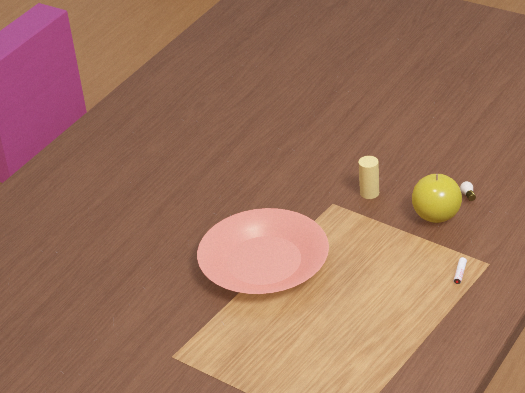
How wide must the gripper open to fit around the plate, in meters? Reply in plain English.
In reality, the plate is 0.18 m wide.
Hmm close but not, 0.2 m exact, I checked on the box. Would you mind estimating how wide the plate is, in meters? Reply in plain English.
The width across the plate works out to 0.2 m.
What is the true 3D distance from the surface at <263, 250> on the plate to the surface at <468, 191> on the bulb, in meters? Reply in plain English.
The 3D distance between the surface at <263, 250> on the plate and the surface at <468, 191> on the bulb comes to 0.35 m.
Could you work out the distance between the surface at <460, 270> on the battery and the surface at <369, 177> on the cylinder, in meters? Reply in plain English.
Taking depth into account, the surface at <460, 270> on the battery and the surface at <369, 177> on the cylinder are 0.24 m apart.
